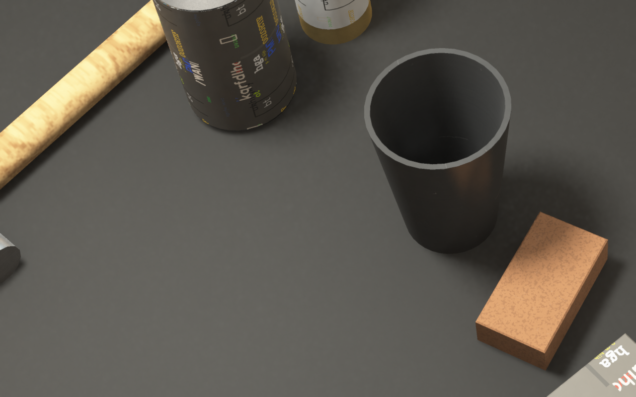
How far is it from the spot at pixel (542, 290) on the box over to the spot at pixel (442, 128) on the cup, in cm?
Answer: 10.5
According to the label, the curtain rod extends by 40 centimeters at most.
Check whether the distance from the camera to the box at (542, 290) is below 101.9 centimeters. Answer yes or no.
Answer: Yes.
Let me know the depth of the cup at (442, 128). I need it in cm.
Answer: 88
